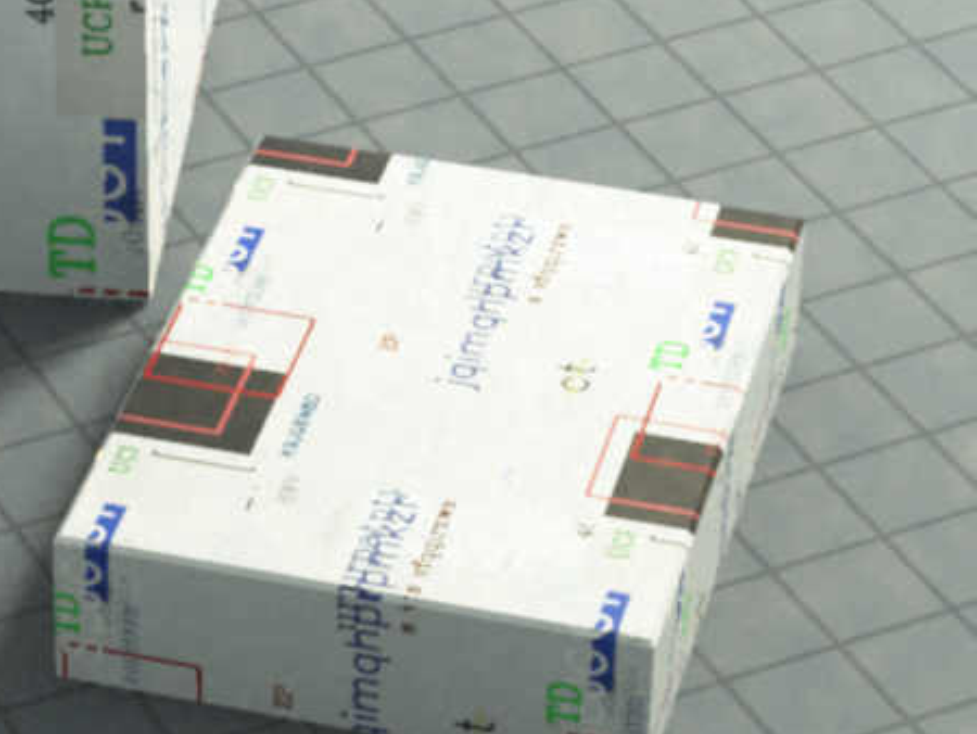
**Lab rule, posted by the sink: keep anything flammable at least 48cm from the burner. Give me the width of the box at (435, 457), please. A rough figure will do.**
approx. 8cm

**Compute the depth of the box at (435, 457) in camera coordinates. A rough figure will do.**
approx. 63cm

